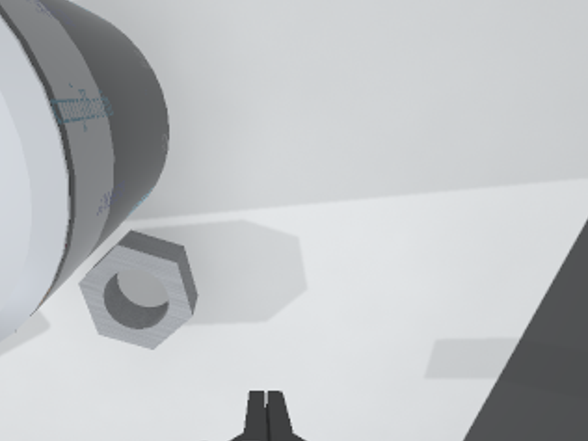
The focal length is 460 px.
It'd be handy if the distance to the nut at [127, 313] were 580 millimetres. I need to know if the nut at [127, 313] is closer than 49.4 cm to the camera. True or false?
true
